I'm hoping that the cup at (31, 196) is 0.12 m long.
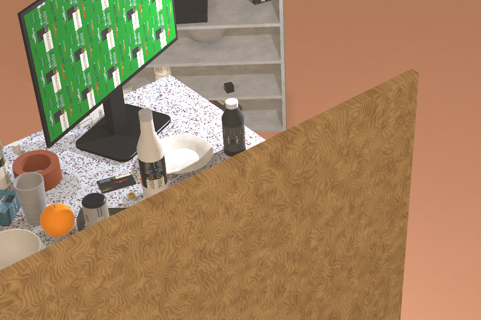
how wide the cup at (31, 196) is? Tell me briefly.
Edge to edge, the cup at (31, 196) spans 0.06 m.

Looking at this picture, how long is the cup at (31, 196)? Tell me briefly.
Along its longest axis, the cup at (31, 196) measures 0.1 m.

